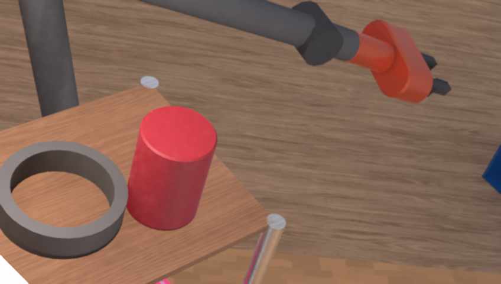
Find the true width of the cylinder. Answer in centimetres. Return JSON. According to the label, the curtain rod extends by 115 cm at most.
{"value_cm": 5.5}

